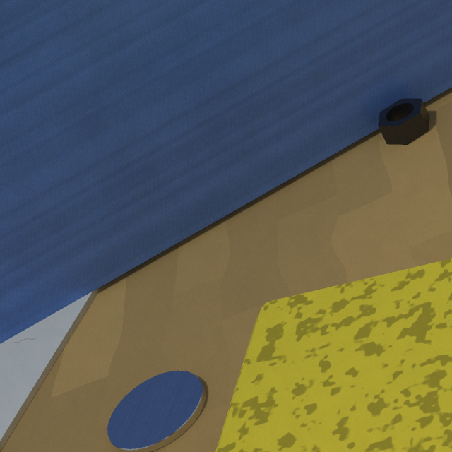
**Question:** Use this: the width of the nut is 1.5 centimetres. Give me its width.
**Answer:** 1.5 centimetres.

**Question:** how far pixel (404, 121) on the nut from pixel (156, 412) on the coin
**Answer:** 11.8 centimetres.

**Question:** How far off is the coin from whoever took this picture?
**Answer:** 33 centimetres.

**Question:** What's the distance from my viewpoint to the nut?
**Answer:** 38.5 centimetres.

